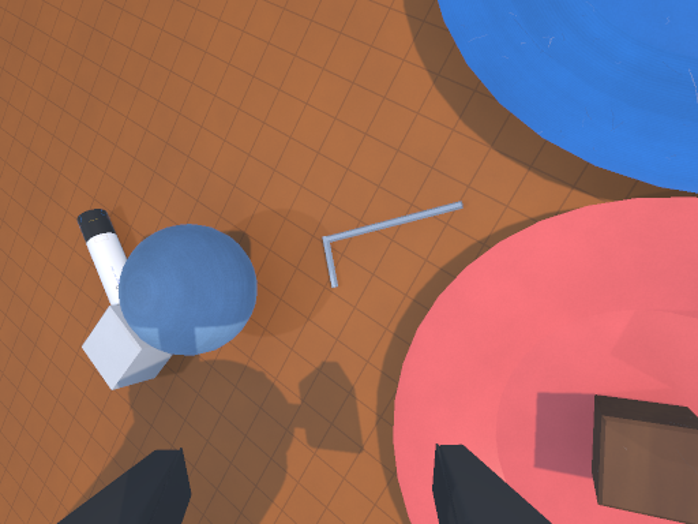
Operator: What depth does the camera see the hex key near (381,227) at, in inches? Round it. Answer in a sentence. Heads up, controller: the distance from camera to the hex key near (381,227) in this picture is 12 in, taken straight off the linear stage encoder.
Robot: The hex key near (381,227) is at a depth of 12 in.
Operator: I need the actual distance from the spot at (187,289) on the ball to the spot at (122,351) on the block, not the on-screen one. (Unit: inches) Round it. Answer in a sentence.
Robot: The spot at (187,289) on the ball and the spot at (122,351) on the block are 4 in apart.
